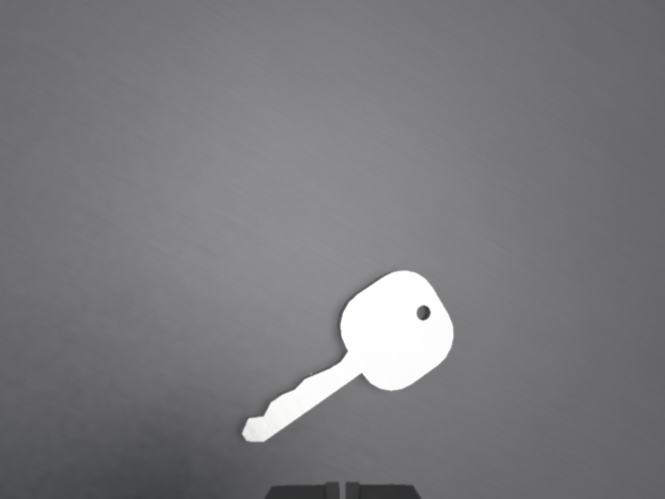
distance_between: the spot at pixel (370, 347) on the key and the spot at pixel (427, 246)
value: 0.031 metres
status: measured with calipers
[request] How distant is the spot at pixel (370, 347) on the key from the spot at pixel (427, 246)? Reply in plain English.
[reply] I get 0.031 metres.
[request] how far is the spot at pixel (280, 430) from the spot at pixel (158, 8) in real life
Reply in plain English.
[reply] Straight line: 0.107 metres.
